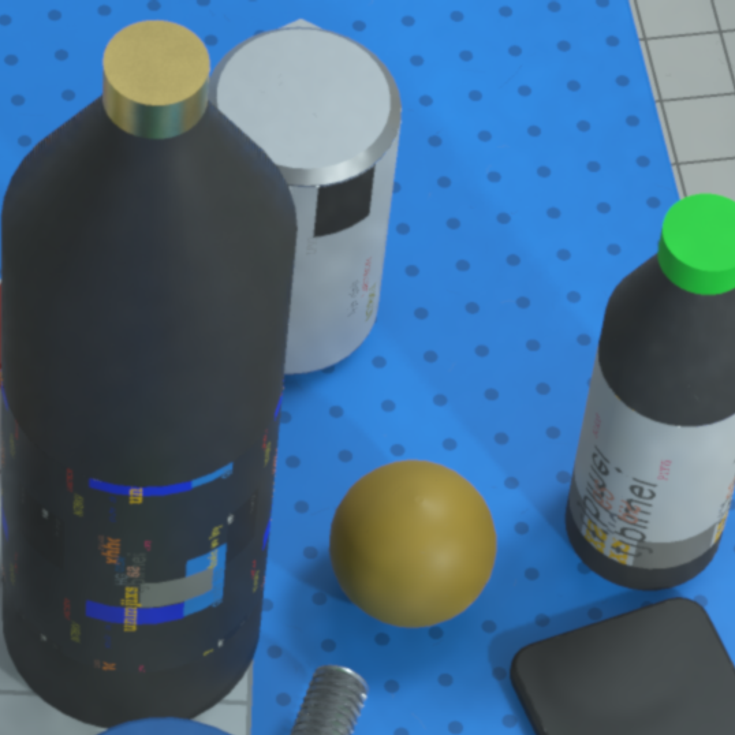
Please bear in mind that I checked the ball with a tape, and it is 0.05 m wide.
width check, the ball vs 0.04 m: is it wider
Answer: Yes
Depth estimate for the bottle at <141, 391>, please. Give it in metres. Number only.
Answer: 1.18
